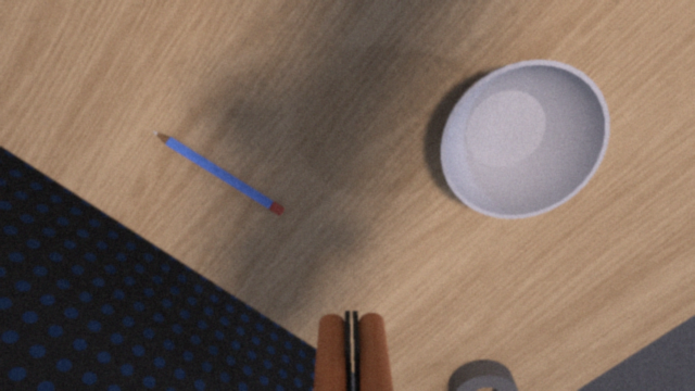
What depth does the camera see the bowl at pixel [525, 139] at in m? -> 0.31m or so.
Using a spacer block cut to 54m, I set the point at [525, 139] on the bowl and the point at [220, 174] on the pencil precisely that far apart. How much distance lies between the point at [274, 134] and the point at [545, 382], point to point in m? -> Straight line: 0.357m.
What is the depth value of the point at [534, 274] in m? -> Close to 0.365m.
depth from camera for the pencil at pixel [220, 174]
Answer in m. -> The pencil at pixel [220, 174] sits about 0.32m away.
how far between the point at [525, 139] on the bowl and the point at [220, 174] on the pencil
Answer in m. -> That 54m doesn't fit this picture. I'd estimate 0.227m.
